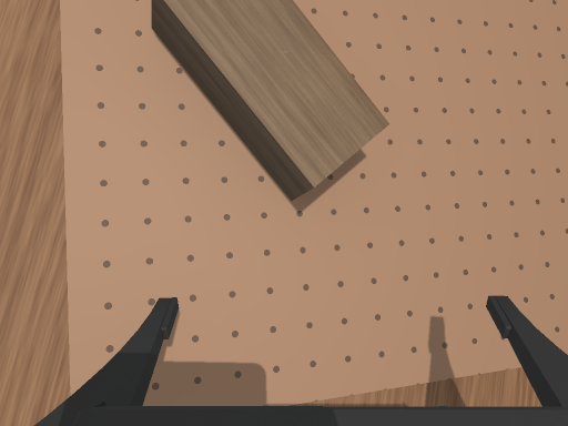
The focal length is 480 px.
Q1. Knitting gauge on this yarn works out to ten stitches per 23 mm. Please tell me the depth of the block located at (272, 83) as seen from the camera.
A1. Close to 163 mm.

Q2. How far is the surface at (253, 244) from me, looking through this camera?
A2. The camera is 182 mm from the surface at (253, 244).

